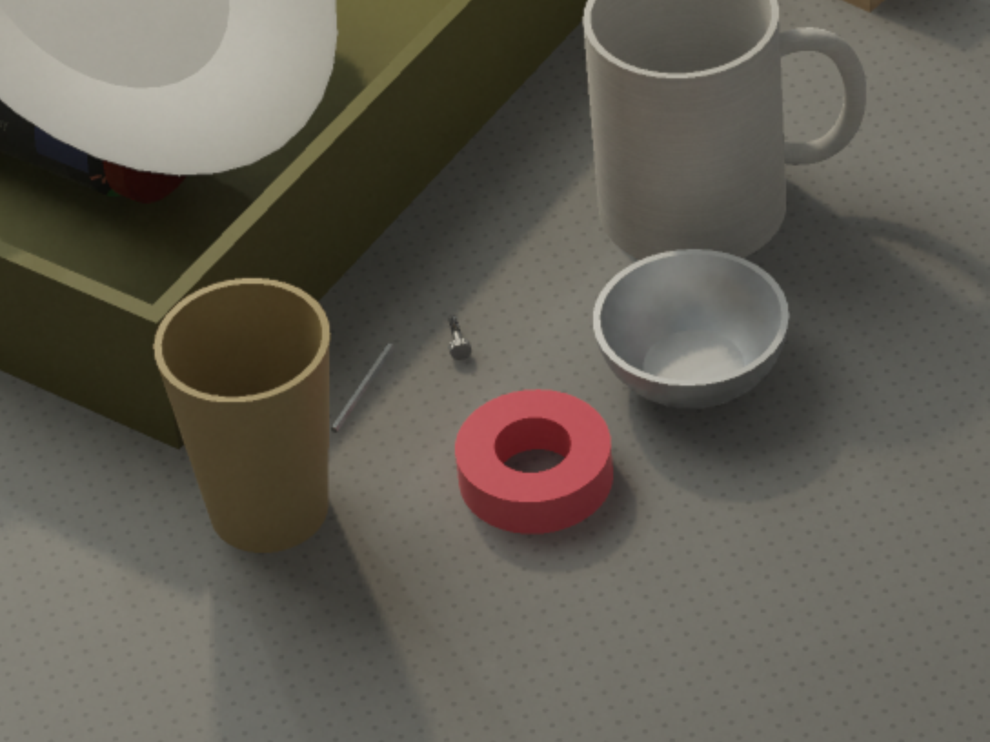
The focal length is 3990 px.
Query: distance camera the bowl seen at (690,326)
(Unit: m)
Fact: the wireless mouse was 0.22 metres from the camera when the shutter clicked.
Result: The camera depth at the bowl seen at (690,326) is 1.71 metres.
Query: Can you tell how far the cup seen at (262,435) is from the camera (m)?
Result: The camera depth at the cup seen at (262,435) is 1.59 metres.
